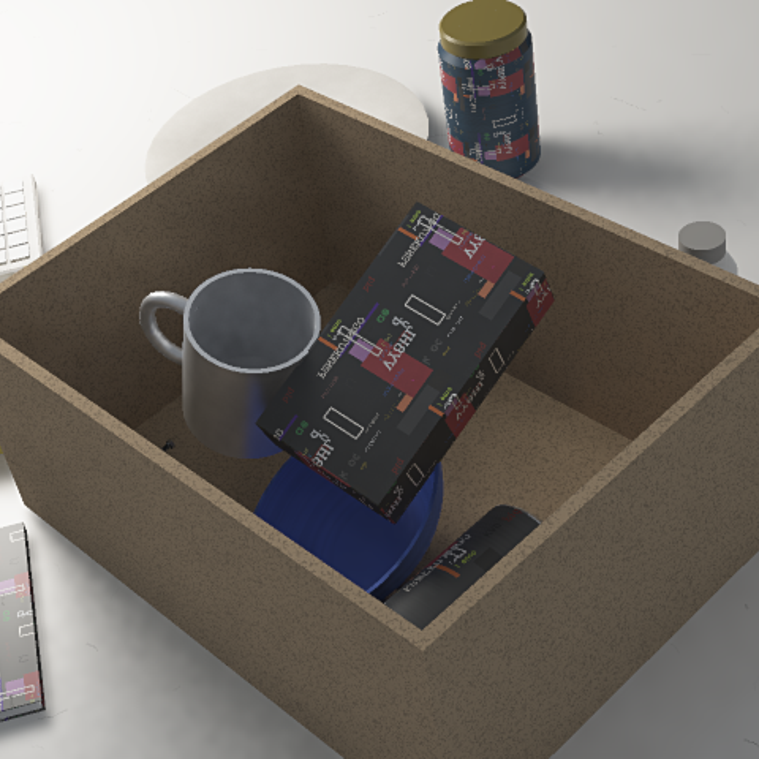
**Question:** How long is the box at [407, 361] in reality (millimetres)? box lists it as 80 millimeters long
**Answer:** 80 millimeters

